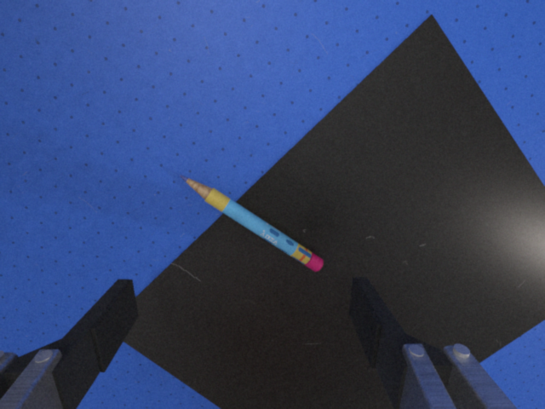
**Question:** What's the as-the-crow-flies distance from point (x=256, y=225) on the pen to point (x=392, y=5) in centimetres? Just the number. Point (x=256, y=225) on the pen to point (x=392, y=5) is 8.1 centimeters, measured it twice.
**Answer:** 8.1

